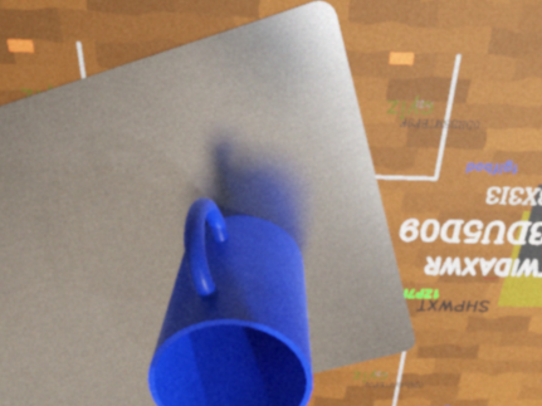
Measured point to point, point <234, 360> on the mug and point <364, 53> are 20 centimeters apart.
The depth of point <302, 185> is 33 centimeters.
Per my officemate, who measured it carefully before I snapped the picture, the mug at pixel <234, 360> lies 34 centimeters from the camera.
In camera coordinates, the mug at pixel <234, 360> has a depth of 34 centimeters.
